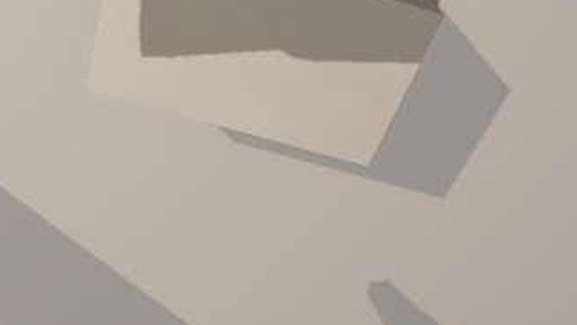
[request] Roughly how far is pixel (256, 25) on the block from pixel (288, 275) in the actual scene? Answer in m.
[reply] ~0.122m
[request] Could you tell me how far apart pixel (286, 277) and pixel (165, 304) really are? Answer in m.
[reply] ~0.051m
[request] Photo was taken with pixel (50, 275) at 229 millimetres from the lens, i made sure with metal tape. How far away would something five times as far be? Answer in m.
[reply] 1.145m
